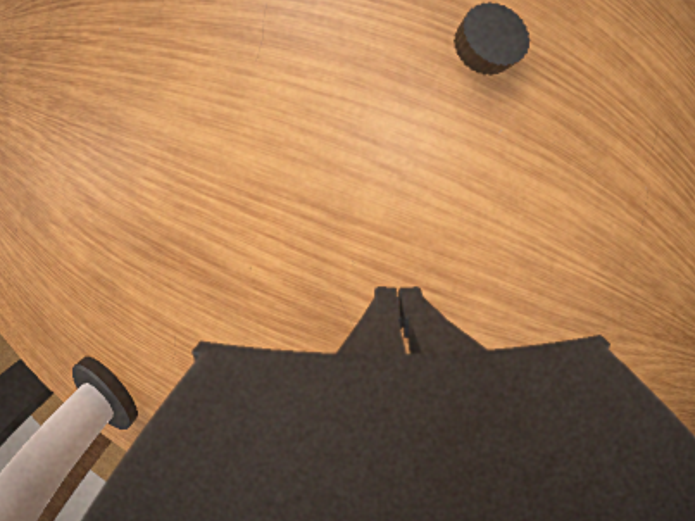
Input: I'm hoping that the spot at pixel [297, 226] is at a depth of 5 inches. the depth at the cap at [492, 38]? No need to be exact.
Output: 4 inches
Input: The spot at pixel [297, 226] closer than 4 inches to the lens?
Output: no
